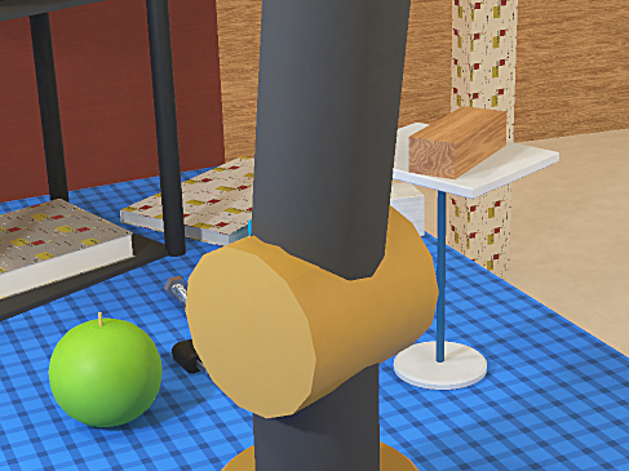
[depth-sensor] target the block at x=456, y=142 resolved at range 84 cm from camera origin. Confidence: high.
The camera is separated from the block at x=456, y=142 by 84 cm.
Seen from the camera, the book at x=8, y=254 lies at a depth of 114.9 cm.
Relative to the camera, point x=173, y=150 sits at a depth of 117.7 cm.
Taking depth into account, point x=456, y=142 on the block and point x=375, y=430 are 22.2 cm apart.
